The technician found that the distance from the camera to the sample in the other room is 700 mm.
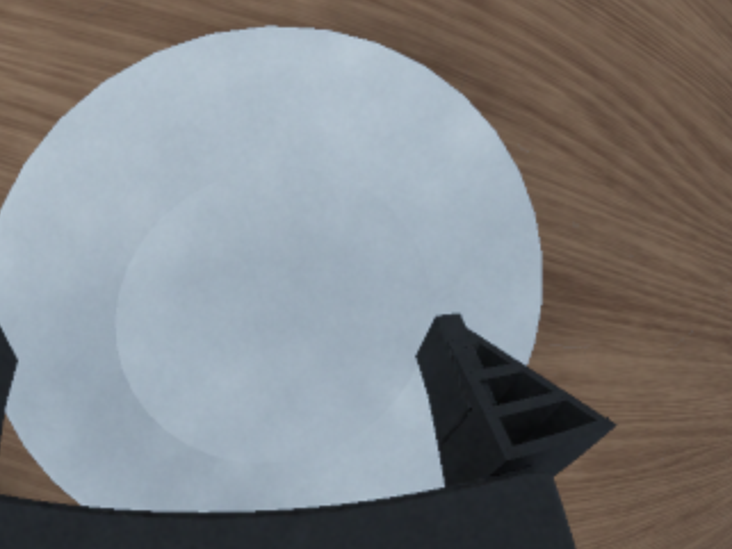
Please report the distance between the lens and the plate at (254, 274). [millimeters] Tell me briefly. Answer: Around 155 mm.
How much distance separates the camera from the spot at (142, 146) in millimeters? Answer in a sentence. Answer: It's about 125 mm away.
